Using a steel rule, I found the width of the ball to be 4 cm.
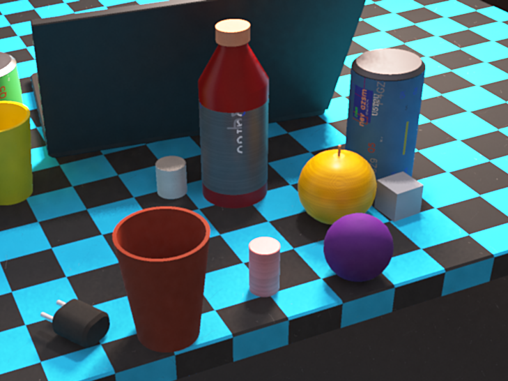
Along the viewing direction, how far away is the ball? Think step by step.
Actual size ≈ 4.0 cm (given)
Edge pixels: (323, 247), (393, 247)
Size in pixels = 393 - 323 = 70 px
Focal length ≈ 860 px
Distance = focal length * actual size / size in pixels = 860 * 4.0 / 70 = 49.1 cm
